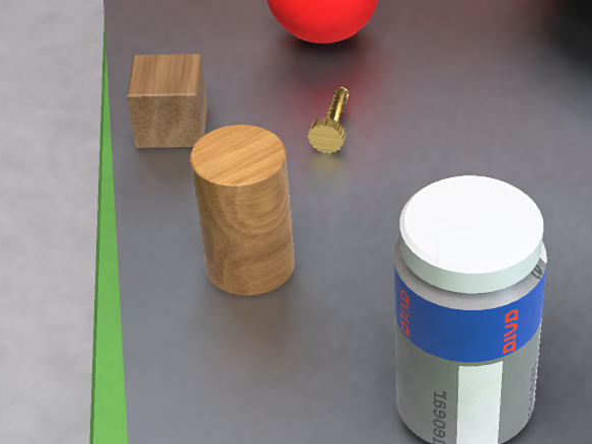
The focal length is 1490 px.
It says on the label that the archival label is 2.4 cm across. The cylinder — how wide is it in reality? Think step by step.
Distance from the camera ≈ 70.1 cm
Edges: (199, 216), (289, 203)
Apparent span = √((289 - 199)² + (216 - 203)²) = 91 px
Actual span = distance from the camera × apparent span / focal length = 70.1 × 91 / 1490 = 4.3 cm
